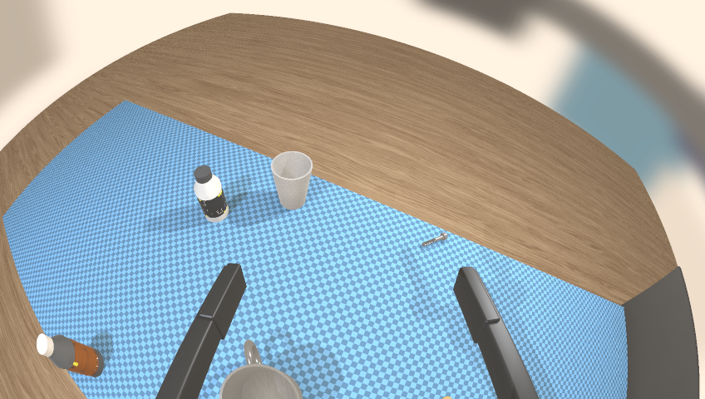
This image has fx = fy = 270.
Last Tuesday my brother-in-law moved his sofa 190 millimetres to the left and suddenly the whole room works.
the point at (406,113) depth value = 2200 millimetres
